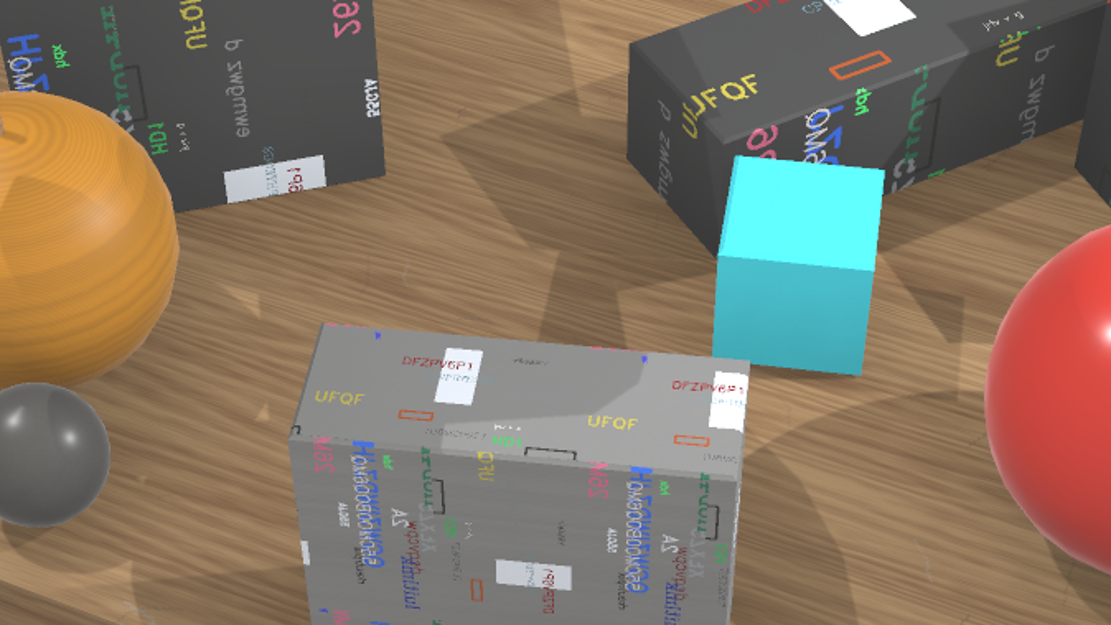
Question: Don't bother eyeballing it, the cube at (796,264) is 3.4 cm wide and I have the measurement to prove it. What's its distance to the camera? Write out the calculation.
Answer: True size ≈ 3.4 cm (your figure)
Edges: (719, 256), (872, 272)
Apparent size = √((872 − 719)² + (272 − 256)²) = 154 px
Focal length ≈ 2400 px
Depth = focal length × true size ÷ apparent size = 2400 × 3.4 ÷ 154 = 53.0 cm
